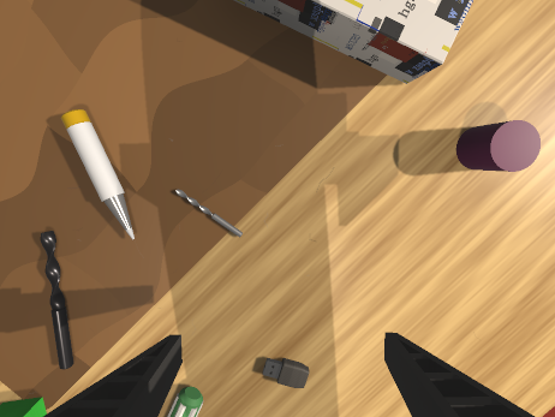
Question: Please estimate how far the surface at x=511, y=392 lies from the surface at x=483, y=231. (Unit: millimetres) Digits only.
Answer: 134

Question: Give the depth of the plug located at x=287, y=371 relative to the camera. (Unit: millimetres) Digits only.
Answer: 254

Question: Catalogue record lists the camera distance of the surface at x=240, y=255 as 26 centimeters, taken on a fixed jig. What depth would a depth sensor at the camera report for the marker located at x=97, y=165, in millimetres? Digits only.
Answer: 231

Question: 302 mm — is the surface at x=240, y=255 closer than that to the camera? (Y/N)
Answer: Y

